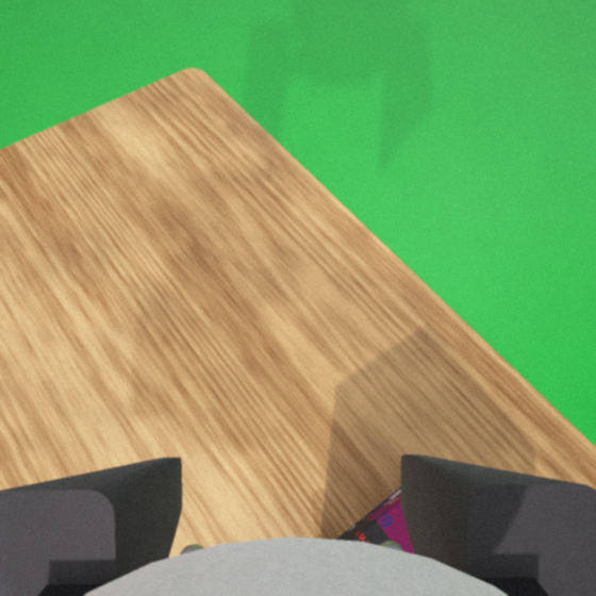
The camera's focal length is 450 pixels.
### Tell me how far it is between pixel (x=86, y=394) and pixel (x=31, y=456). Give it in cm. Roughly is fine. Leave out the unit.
4

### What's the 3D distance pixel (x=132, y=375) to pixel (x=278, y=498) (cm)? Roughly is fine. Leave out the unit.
10

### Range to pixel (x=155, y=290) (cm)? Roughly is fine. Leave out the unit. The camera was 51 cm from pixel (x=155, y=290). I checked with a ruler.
51

